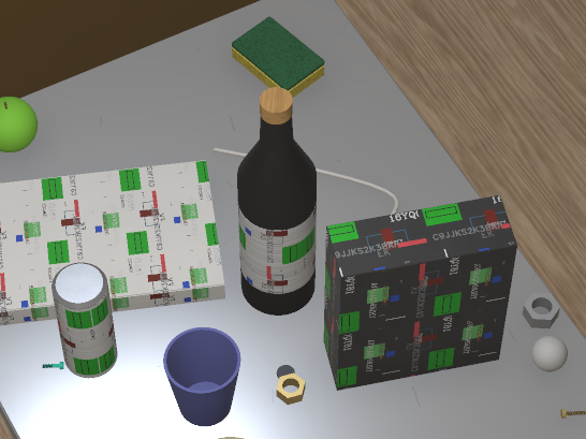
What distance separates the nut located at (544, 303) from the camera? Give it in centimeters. 204 centimeters.
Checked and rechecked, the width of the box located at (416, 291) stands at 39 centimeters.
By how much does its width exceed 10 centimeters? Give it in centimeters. That comes to 29 centimeters.
